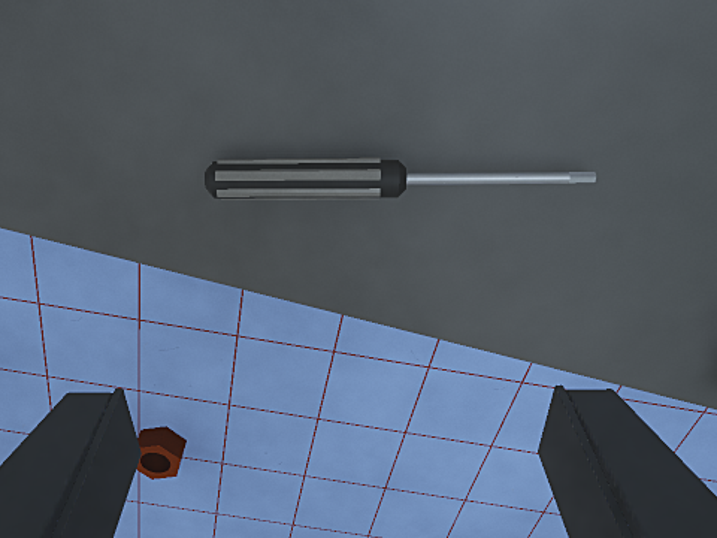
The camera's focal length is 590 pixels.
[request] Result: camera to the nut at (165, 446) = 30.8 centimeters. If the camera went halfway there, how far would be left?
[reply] It works out to 15.4 centimeters.
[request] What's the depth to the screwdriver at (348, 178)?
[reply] Depth: 22 centimeters.
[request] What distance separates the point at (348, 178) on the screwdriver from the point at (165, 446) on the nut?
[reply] 18.4 centimeters
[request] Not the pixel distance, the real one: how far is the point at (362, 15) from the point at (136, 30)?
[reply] 8 centimeters
